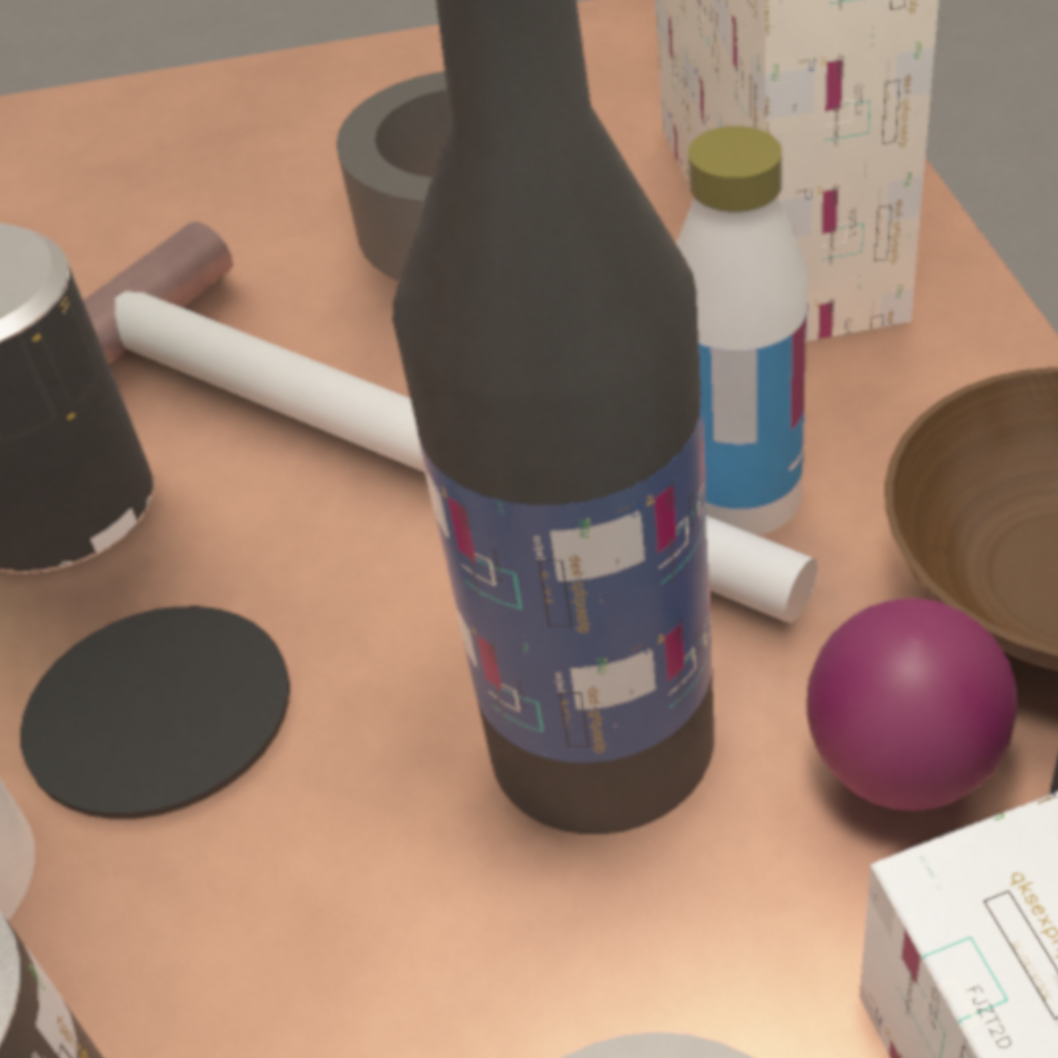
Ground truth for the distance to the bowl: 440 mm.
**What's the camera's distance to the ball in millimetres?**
339 mm

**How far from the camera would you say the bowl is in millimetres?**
440 mm

